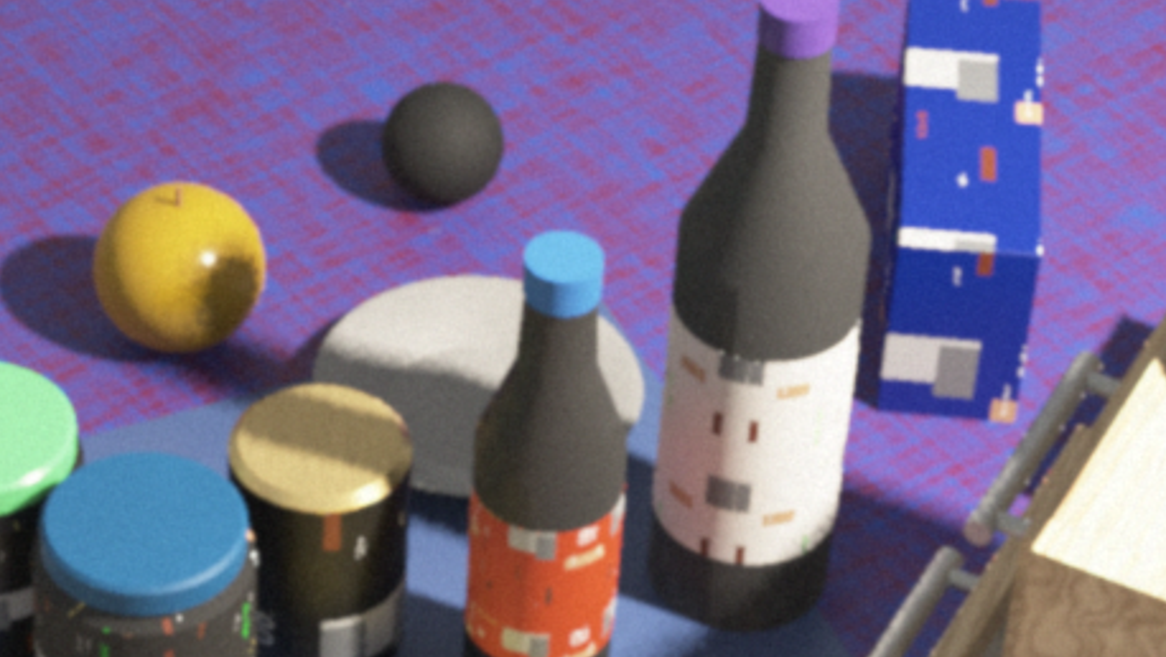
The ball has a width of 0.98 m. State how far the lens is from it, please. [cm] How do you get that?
0.98 m can't be right, so I'll go by the picture.
Physical size ≈ 5.4 cm
Edges: (383, 143), (502, 143)
Apparent size = 502 - 383 = 119 px
Focal length ≈ 4600 px
Distance from the camera = focal length * physical size / apparent size = 4600 * 5.4 / 119 = 208.7 cm
